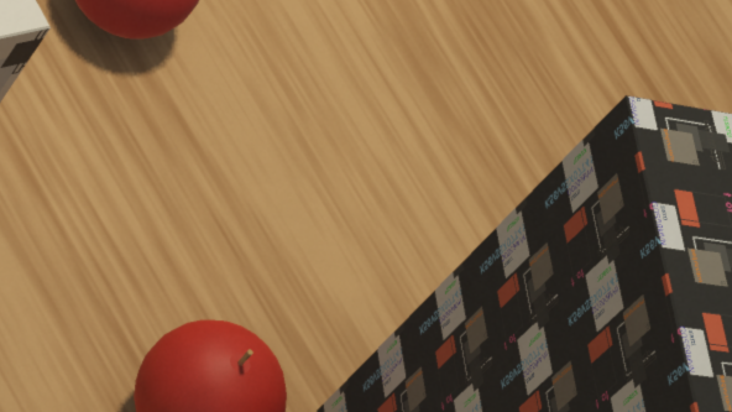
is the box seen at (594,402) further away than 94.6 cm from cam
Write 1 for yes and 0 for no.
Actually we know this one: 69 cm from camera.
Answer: 0
